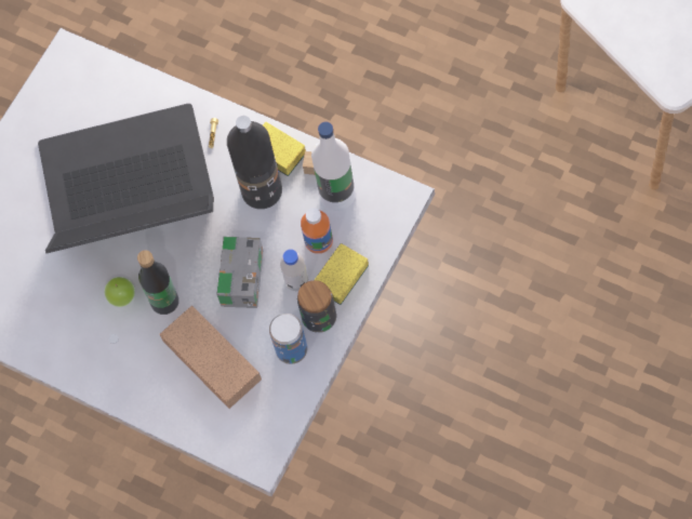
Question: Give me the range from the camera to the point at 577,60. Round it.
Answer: Around 480 cm

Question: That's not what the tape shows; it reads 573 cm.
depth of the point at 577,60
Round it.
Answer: 573 cm

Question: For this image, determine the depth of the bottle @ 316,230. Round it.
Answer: Around 425 cm

